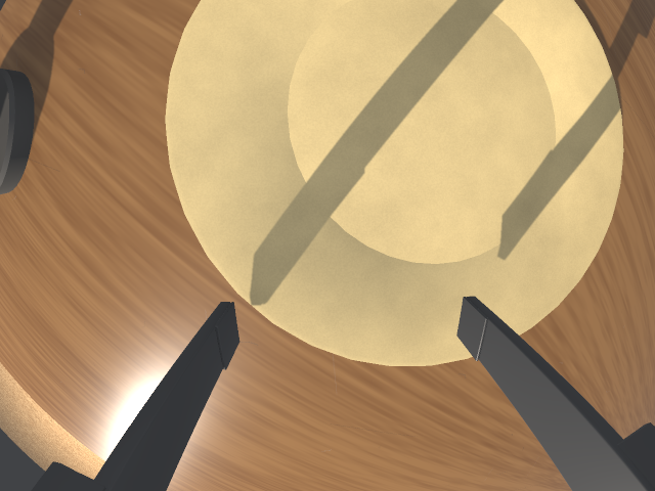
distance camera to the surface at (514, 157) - 5 in.
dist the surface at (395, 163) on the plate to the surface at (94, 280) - 7 in.
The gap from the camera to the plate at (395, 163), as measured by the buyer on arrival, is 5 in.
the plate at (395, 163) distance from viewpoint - 5 in.
